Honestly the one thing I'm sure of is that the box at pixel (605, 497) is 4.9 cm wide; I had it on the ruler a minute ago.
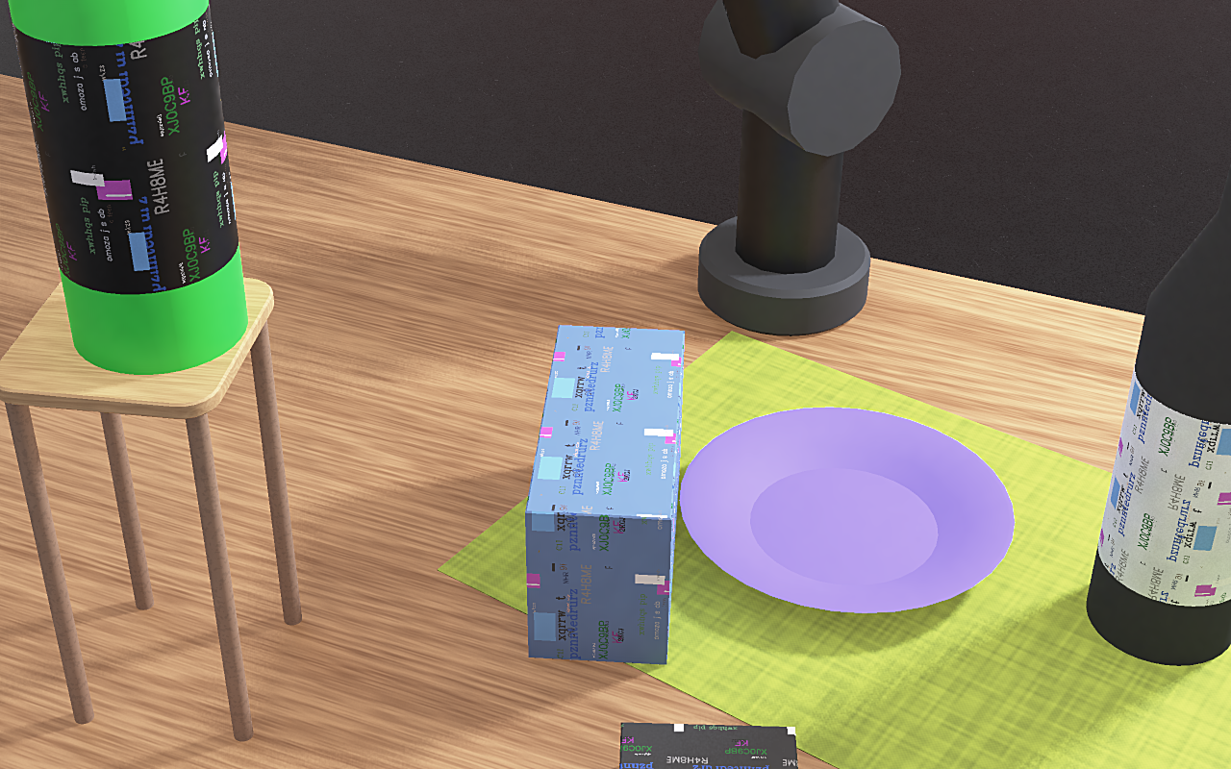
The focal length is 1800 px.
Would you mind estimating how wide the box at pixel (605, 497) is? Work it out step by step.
Physical span ≈ 4.9 cm (from the question)
No estimate is needed, so the answer is 4.9 cm.
